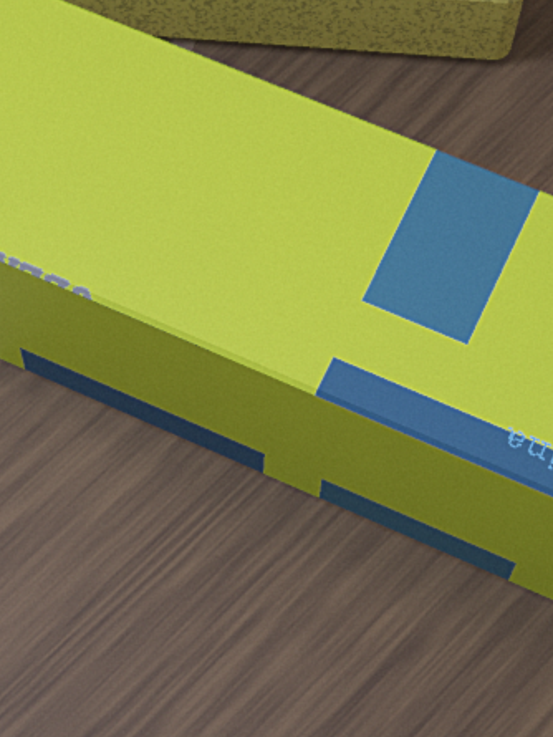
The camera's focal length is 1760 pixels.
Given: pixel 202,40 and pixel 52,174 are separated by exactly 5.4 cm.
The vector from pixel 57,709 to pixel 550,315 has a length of 7.6 cm.
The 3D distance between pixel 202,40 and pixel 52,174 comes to 5.4 cm.
